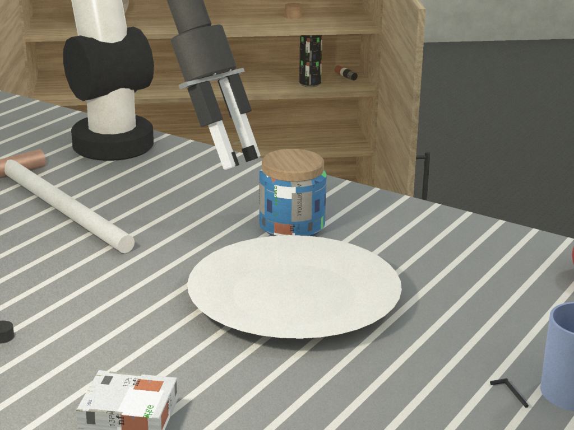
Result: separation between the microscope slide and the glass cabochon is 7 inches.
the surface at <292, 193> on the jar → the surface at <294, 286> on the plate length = 6 inches
